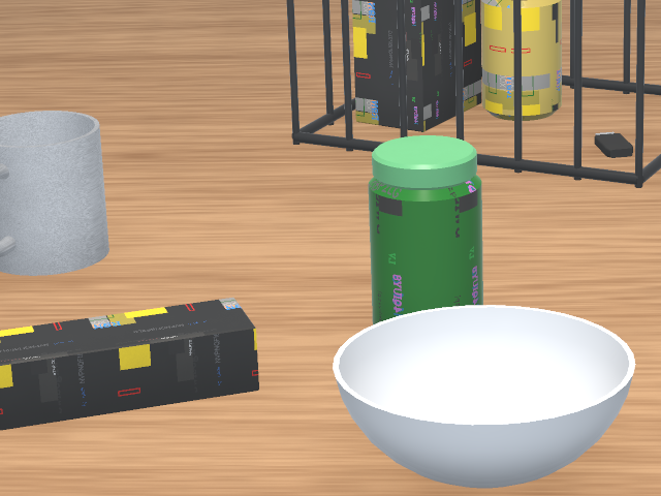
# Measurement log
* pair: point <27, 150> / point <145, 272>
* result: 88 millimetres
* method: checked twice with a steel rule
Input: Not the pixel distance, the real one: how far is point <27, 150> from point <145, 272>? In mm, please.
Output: 88 millimetres
